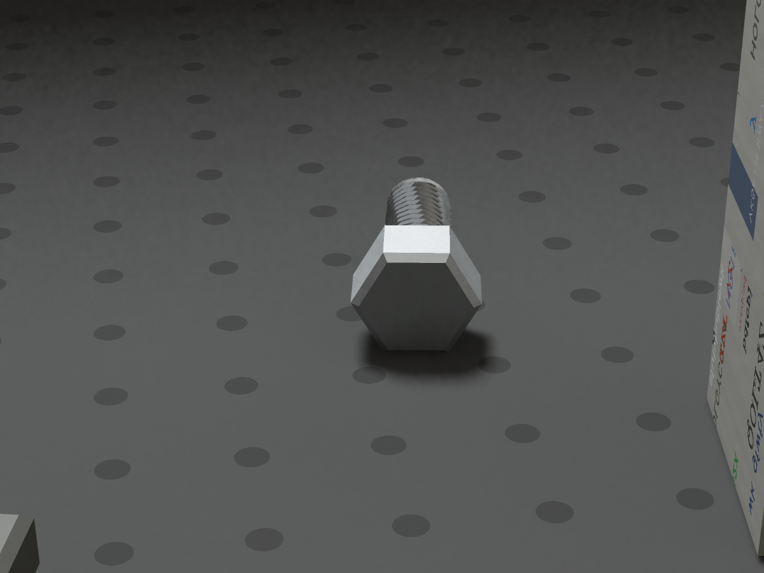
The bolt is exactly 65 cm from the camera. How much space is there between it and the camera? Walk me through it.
Distance from the camera ≈ 65.0 cm, as given
There's nothing to calculate: the depth is 65.0 cm.
